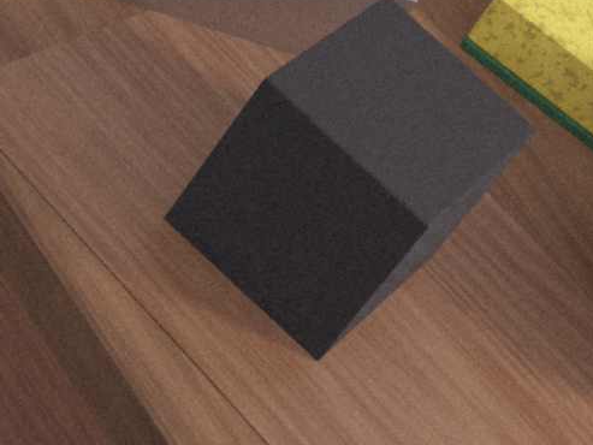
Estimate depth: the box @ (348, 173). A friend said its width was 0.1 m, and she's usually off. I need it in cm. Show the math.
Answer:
Real span ≈ 13.1 cm
Edge pixels: (238, 288), (452, 53)
Apparent span = sqrt((452 - 238)^2 + (288 - 53)^2) = 318 px
Focal length ≈ 2340 px
Distance from the camera = focal length * real span / apparent span = 2340 * 13.1 / 318 = 96.4 cm
